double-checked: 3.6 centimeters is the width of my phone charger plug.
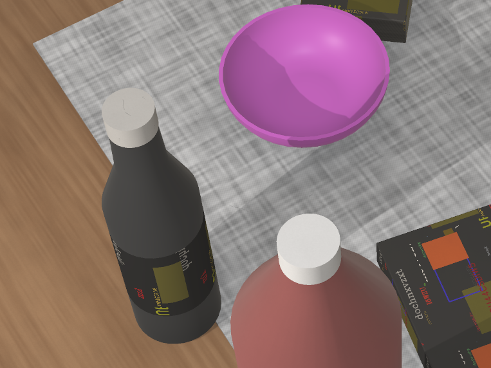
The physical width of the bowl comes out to 12.5 centimeters.
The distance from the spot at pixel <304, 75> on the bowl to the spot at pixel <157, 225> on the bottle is 27.3 centimeters.
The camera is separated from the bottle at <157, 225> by 91.1 centimeters.
